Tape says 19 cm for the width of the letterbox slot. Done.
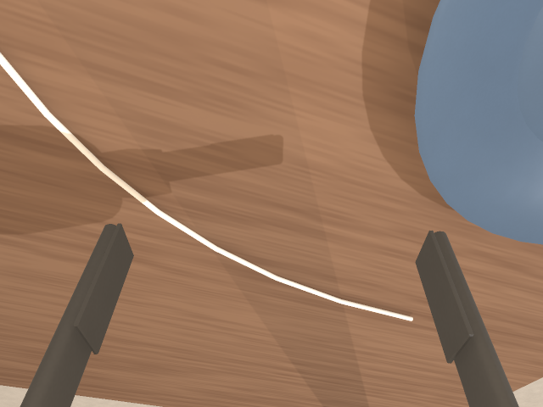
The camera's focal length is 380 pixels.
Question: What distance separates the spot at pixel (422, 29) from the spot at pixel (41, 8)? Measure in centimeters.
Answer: 14.4 cm.

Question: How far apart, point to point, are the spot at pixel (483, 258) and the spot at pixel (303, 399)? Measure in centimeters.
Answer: 26.6 cm.

